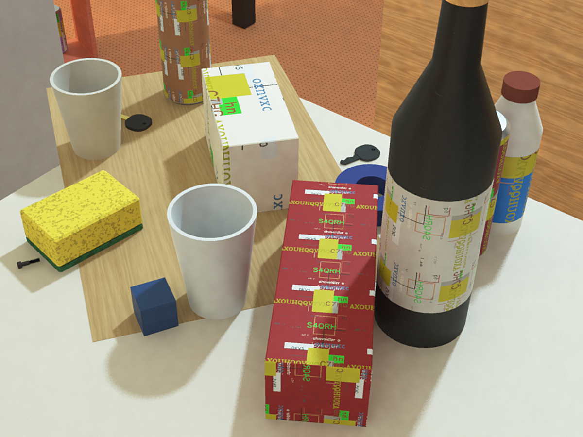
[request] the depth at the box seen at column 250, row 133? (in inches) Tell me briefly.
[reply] Close to 31.4 inches.
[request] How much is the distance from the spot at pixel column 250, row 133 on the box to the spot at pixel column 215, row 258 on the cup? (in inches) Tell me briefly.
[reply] About 6.3 inches, straight-line.
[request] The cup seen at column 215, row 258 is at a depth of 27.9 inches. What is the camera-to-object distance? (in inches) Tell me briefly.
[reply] 27.9 inches, going by the figure you gave.
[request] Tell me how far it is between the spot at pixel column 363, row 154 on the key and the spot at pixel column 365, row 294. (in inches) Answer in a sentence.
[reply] I get 11 inches.
